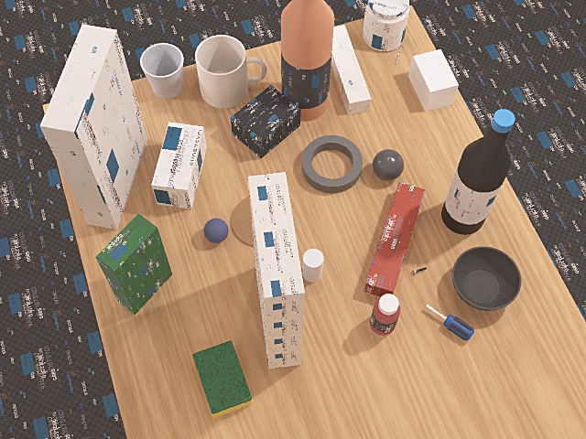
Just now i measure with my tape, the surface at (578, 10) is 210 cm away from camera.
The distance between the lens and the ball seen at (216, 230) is 99.3 cm.
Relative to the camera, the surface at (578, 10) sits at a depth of 210 cm.
